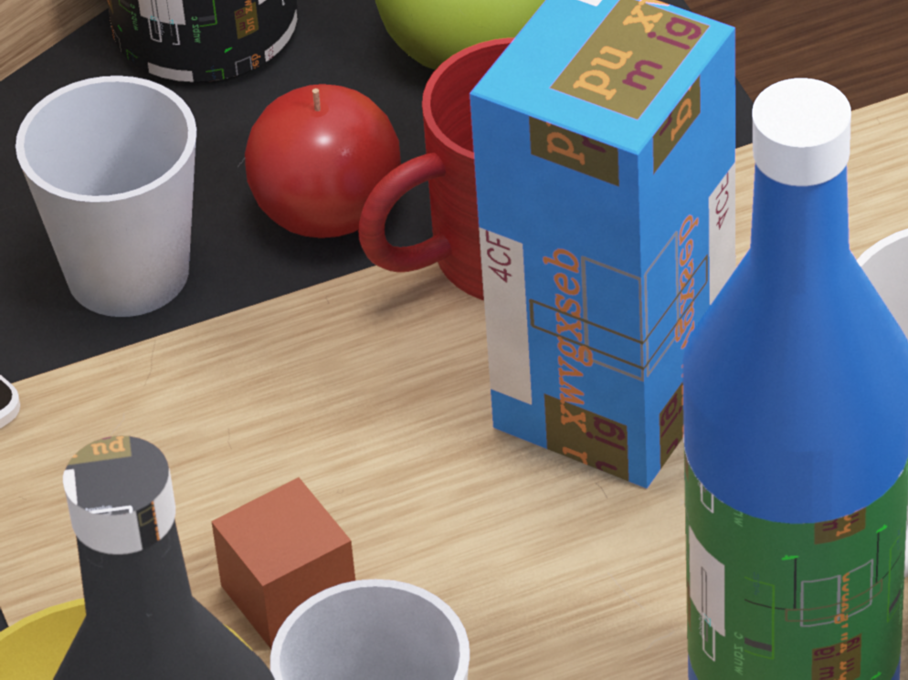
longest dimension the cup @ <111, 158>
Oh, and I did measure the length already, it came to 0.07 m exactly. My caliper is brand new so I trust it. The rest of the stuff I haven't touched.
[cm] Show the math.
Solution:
Real span ≈ 7.0 cm (given)
No estimate is needed, so the answer is 7.0 cm.
